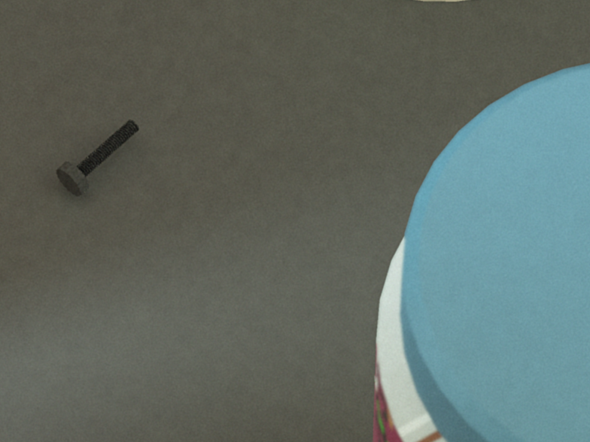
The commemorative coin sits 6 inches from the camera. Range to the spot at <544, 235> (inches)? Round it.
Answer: Roughly 12 inches.
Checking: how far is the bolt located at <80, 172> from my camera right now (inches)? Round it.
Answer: Around 19 inches.
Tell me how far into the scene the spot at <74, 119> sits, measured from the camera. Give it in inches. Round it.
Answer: 20 inches.
